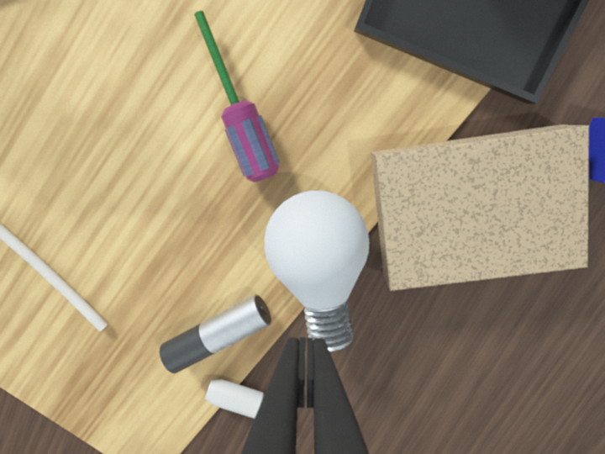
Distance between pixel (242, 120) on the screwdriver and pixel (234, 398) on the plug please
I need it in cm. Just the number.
17

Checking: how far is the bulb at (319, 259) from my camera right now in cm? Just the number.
21

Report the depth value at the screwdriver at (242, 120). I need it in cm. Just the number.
23

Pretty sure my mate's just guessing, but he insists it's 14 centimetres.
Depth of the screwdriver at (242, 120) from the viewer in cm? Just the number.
23

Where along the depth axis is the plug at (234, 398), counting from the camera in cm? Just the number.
28

